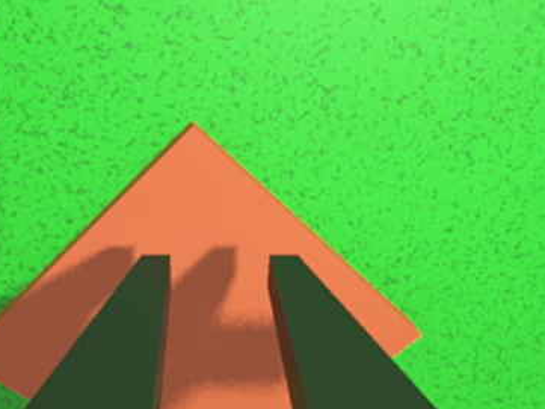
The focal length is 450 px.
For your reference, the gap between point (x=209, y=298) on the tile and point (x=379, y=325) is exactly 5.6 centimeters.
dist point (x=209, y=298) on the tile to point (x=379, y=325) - 5.6 centimeters.
